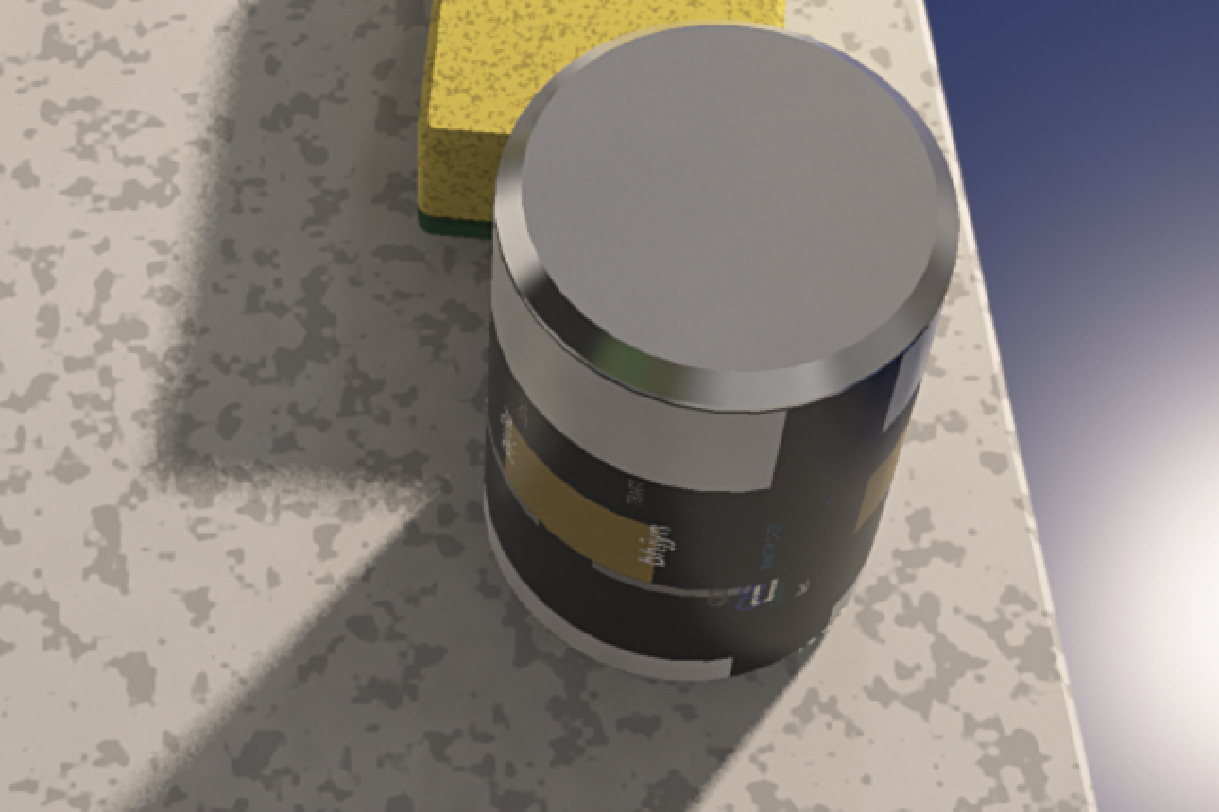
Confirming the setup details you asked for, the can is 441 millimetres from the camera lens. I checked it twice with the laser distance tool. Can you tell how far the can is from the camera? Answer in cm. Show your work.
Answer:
Distance ≈ 44.1 cm (given)
There's nothing to calculate: the depth is 44.1 cm.
